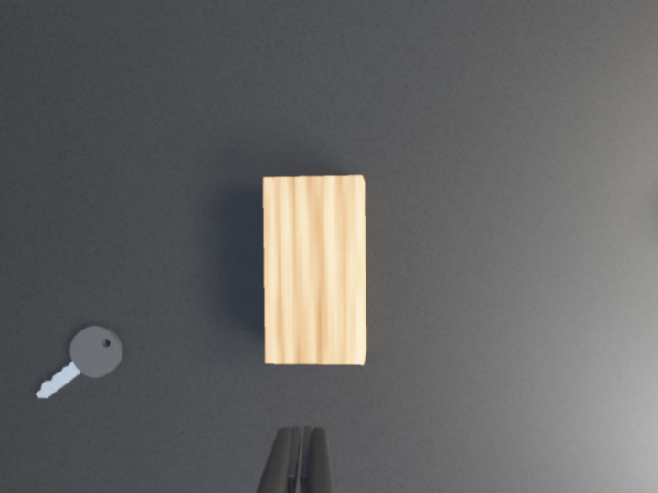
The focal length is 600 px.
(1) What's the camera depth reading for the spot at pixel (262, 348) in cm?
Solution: 26.4cm.
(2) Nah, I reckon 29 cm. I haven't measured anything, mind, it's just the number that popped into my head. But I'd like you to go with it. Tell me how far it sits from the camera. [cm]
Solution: 26.4cm.
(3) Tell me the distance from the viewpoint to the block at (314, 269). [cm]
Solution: 23.3cm.
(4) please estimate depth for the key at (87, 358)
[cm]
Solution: 26.8cm.
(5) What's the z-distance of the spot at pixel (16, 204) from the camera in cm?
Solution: 27.4cm.
